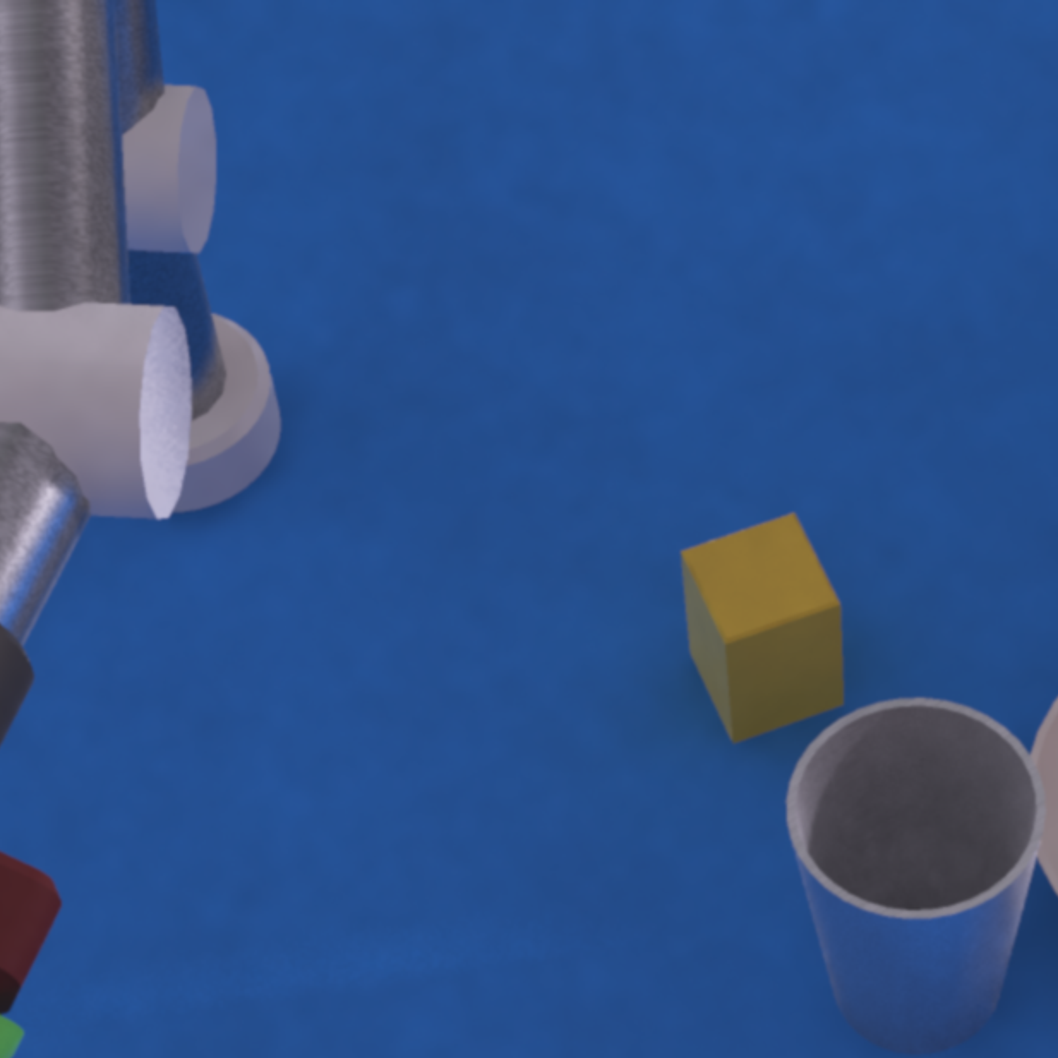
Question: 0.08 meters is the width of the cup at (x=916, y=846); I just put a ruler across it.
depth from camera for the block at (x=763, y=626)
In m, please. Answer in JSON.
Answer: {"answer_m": 1.33}

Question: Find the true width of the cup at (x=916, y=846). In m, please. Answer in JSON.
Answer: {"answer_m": 0.08}

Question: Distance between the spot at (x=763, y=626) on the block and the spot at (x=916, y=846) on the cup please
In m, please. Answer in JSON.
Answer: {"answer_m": 0.09}

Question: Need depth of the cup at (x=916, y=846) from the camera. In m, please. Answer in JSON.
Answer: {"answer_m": 1.32}

